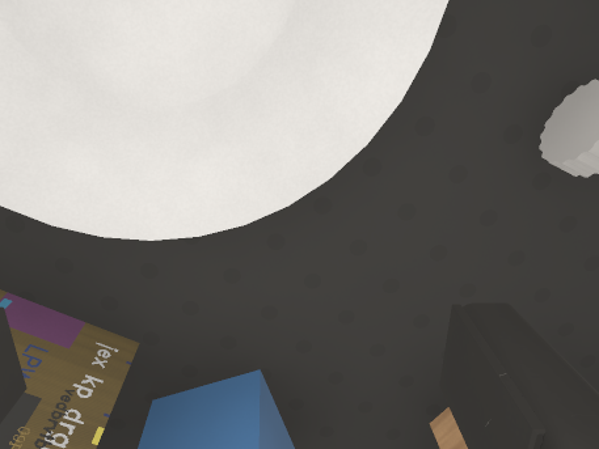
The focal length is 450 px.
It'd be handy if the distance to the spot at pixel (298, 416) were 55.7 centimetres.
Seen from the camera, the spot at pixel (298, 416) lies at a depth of 16.9 centimetres.
